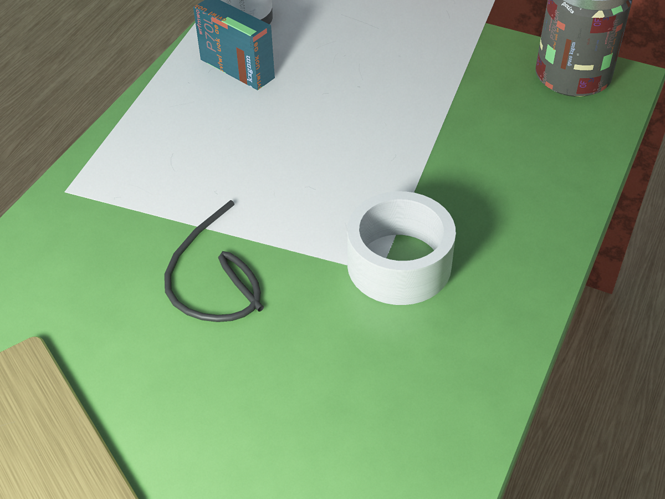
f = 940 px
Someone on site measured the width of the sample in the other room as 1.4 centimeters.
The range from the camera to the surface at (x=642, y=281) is 187 centimeters.
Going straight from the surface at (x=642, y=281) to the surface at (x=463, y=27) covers 93 centimeters.
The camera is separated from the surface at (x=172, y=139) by 100 centimeters.
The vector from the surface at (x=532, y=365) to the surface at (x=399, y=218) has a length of 19 centimeters.
